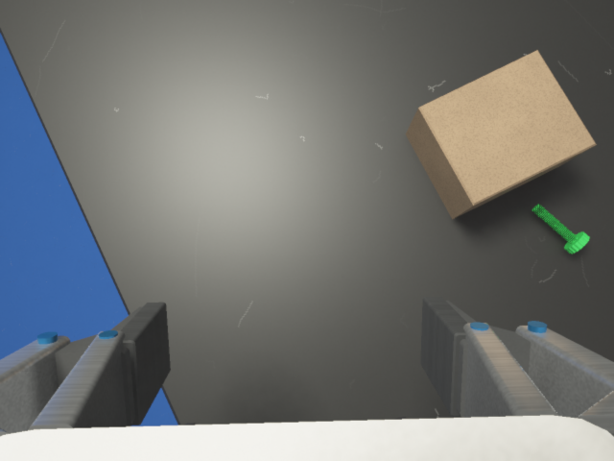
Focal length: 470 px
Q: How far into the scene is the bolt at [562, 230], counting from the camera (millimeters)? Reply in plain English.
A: Depth: 235 mm.
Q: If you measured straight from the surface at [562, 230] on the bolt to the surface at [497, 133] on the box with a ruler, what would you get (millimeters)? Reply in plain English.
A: approx 64 mm
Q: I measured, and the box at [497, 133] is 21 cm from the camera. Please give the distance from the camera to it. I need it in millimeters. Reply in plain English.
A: 210 mm from the camera.
